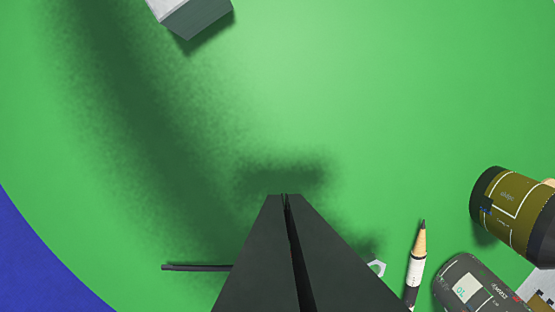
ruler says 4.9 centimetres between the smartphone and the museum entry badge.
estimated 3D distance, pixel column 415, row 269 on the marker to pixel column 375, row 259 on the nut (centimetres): 4
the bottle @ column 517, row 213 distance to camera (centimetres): 11.9
